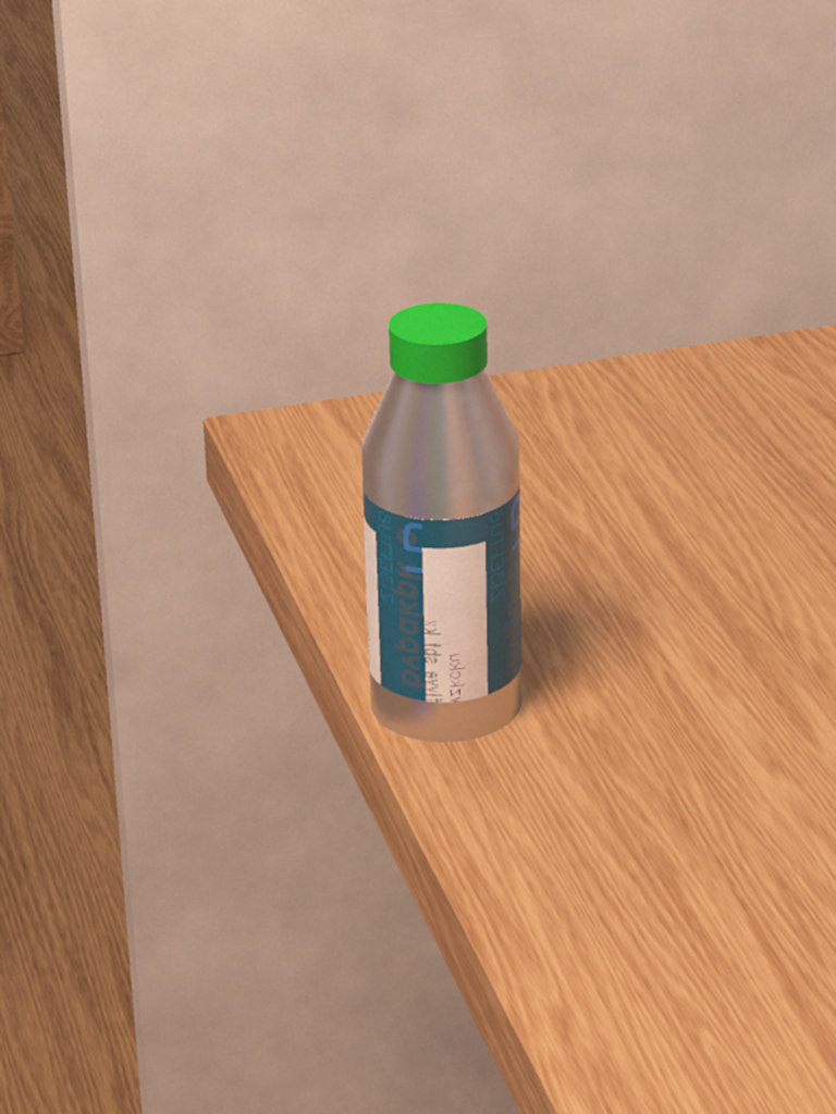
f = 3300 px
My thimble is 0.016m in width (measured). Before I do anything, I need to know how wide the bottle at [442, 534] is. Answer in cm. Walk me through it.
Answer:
Depth ≈ 102.4 cm
Opposite edges: (363, 524), (519, 520)
Size in the image = √((519 - 363)² + (524 - 520)²) = 156 px
Physical size = depth · size in the image / focal length = 102.4 · 156 / 3300 = 4.8 cm
